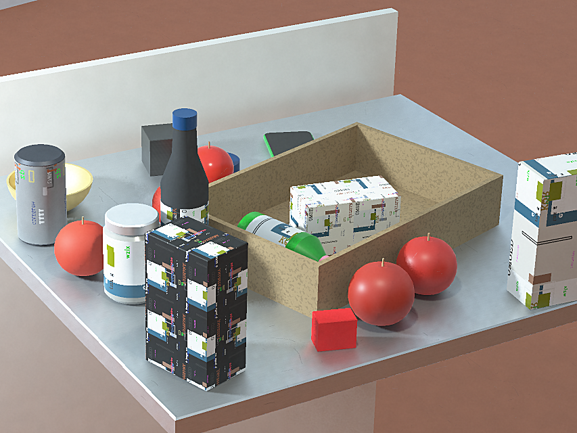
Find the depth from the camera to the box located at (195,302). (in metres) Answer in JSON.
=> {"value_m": 1.9}
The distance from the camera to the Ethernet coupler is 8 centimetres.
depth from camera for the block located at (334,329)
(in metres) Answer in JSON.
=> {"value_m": 2.01}
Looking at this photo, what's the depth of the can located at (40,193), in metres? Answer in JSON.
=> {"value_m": 2.21}
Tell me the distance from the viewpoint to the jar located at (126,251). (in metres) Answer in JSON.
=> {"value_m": 2.07}
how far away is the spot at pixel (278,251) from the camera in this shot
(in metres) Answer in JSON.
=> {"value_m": 2.1}
